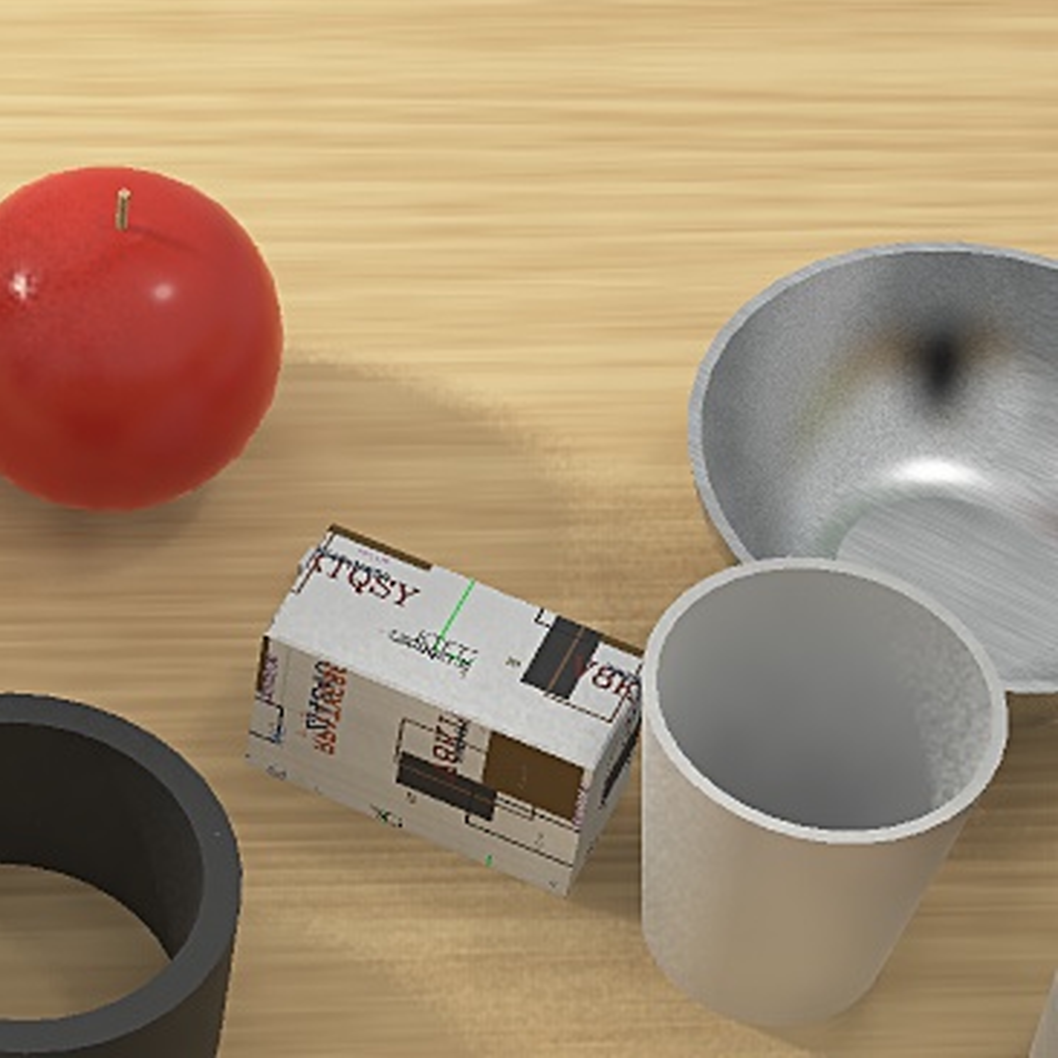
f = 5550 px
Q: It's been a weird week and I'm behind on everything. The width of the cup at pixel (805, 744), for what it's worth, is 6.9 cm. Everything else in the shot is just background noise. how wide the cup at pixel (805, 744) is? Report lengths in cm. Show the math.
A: True size = 6.9 cm (given)
There's nothing to calculate: the width is 6.9 cm.
